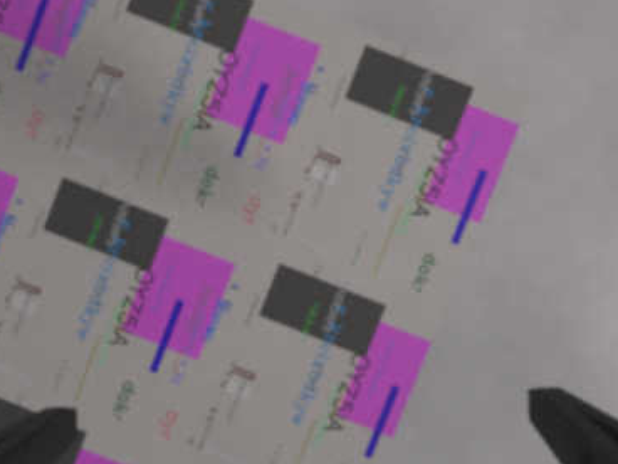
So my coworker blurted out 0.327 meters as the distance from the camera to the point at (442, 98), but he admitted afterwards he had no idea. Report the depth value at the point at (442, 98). 0.196 meters
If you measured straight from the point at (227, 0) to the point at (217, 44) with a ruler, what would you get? 0.015 meters
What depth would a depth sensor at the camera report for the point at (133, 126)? 0.205 meters
